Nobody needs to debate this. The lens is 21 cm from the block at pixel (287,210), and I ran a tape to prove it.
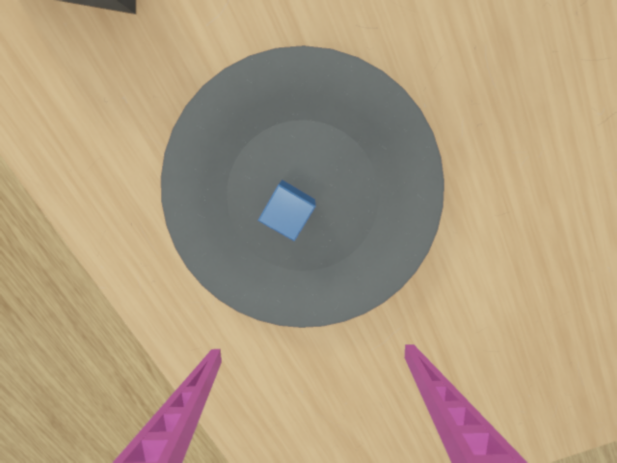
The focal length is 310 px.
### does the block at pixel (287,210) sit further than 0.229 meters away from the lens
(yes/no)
No

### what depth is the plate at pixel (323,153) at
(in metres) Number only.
0.228

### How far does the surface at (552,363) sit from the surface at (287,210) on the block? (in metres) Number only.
0.281

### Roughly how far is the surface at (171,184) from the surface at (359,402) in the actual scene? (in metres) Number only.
0.255

